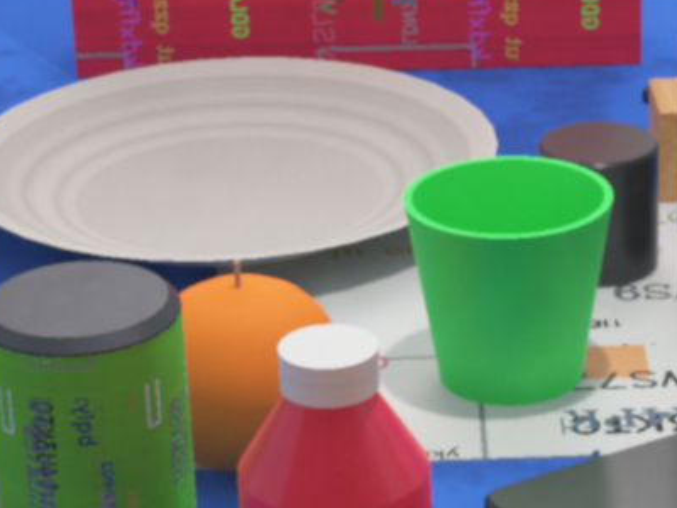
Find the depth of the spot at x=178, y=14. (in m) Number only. 1.421
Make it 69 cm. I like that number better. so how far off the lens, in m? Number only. 1.421
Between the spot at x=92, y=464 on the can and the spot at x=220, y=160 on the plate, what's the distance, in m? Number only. 0.444
